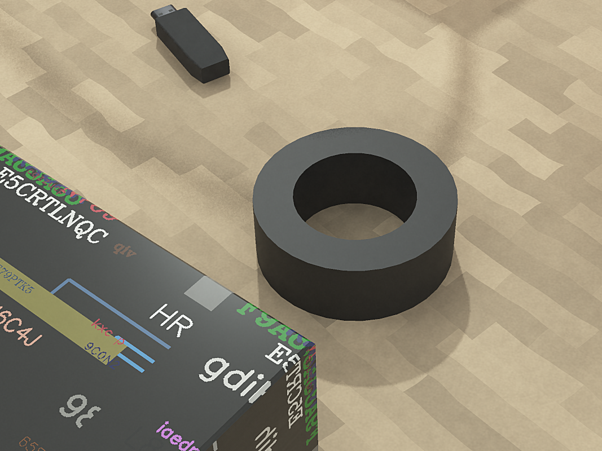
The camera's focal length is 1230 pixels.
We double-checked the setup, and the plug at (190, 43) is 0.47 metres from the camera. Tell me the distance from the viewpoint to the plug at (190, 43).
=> 0.47 metres
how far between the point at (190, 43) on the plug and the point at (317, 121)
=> 0.06 metres
